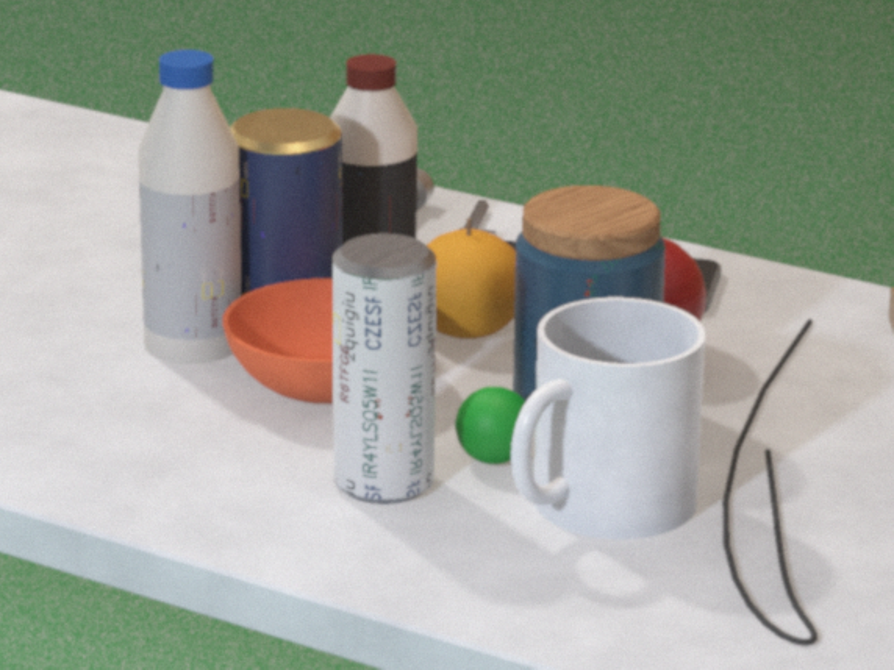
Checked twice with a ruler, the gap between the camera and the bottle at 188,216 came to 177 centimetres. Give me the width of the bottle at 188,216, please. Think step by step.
Depth ≈ 177.0 cm, as given
Edges: (139, 207), (237, 206)
Apparent span = sqrt((237 - 139)^2 + (207 - 206)^2) = 98 px
Focal length ≈ 3140 px
True span = depth * apparent span / focal length = 177.0 * 98 / 3140 = 5.5 cm
